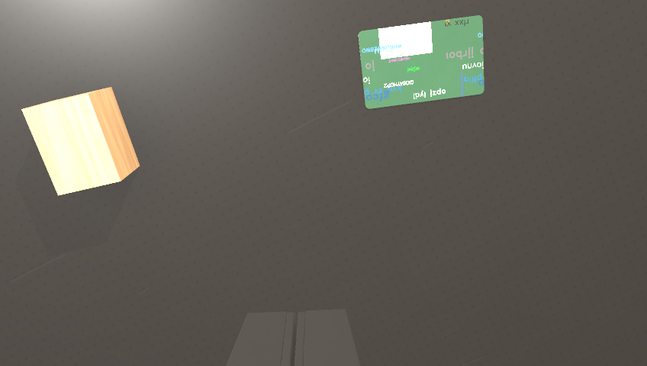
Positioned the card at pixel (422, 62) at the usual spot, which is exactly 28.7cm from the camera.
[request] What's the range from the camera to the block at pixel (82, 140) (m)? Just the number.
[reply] 0.263
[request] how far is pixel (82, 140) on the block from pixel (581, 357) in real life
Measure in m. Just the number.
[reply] 0.377
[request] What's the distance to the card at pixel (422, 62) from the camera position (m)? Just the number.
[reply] 0.287
